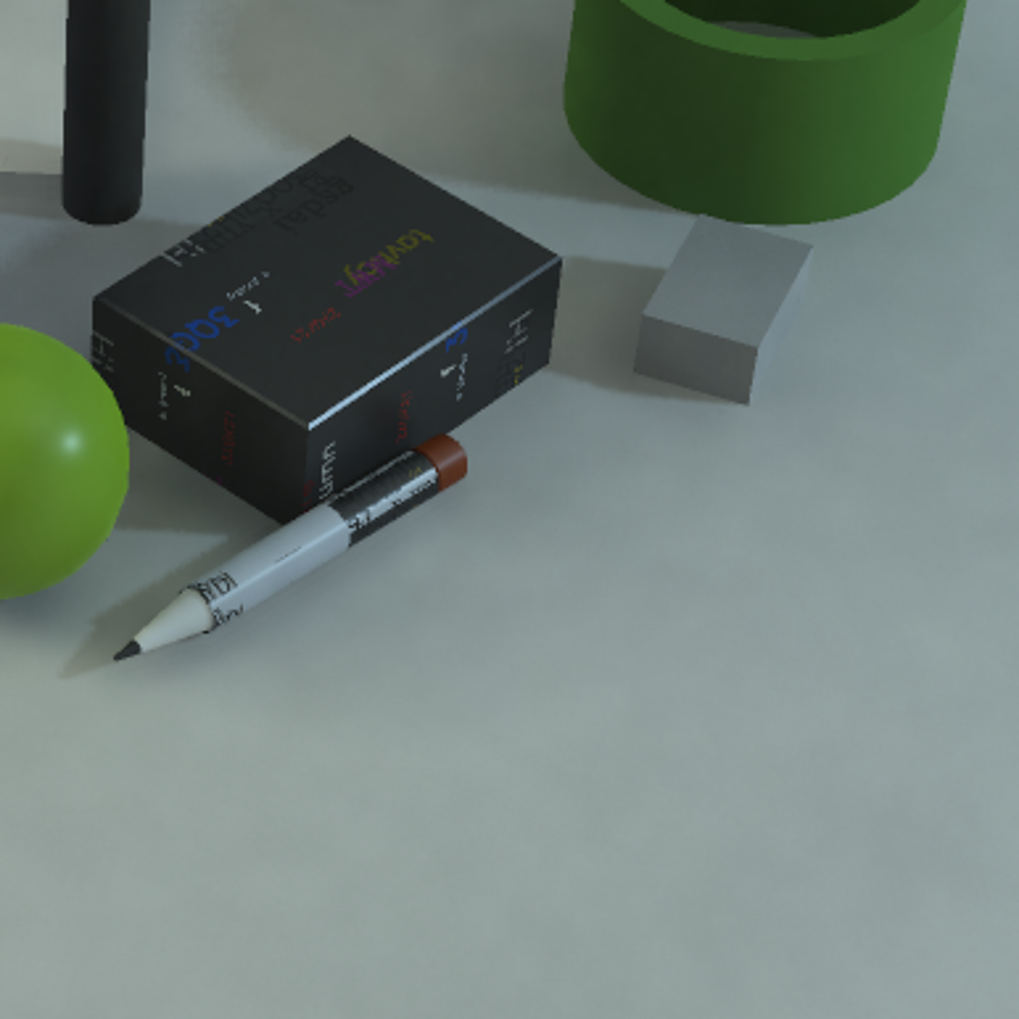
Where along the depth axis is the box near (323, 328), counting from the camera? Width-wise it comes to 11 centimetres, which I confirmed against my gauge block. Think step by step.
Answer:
Real span = 11.0 cm (as stated)
Opposite edges: (151, 440), (497, 221)
Span in pixels = √((497 - 151)² + (440 - 221)²) = 409 px
Focal length ≈ 4350 px
Distance = focal length × real span / span in pixels = 4350 × 11.0 / 409 = 117.0 cm
